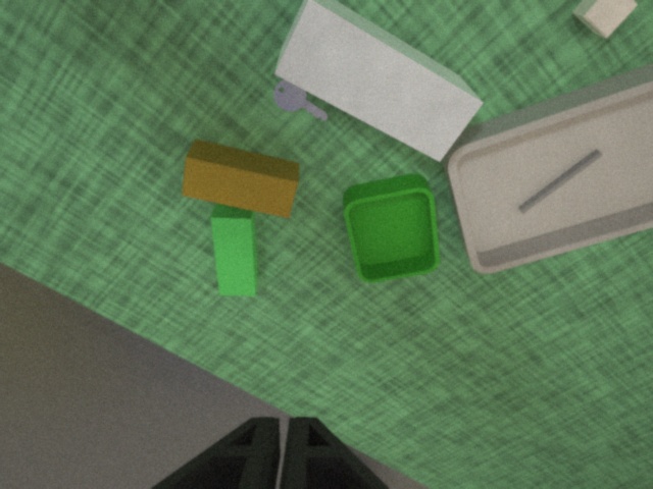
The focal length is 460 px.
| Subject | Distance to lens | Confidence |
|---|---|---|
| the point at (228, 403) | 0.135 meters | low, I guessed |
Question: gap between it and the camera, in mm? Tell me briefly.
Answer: Along the camera's viewing axis, the point at (228, 403) is 1792 mm out.

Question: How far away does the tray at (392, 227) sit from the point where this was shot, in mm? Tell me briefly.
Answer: The tray at (392, 227) is at a depth of 421 mm.

